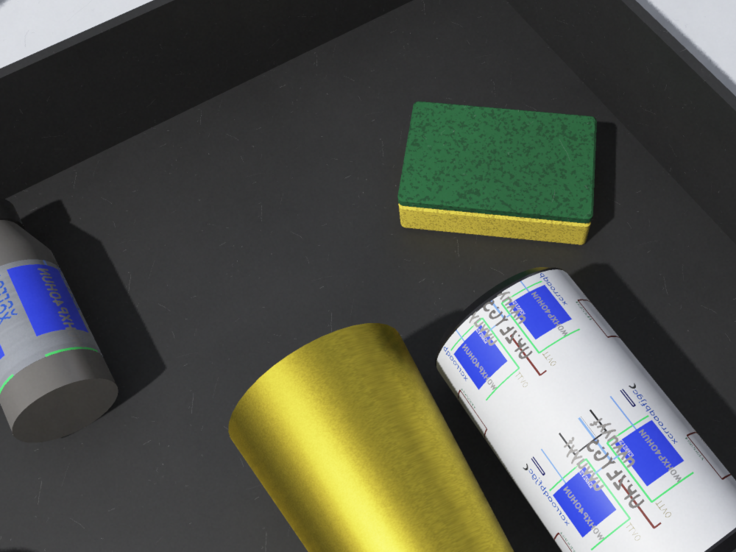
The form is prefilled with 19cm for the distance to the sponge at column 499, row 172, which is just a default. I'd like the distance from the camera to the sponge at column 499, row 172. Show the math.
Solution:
Real span: about 8.8 cm
Opposite edges: (403, 164), (594, 181)
Apparent span = sqrt((594 - 403)^2 + (181 - 164)^2) = 192 px
Focal length: about 880 px
Distance from the camera = focal length * real span / apparent span = 880 * 8.8 / 192 = 40.3 cm
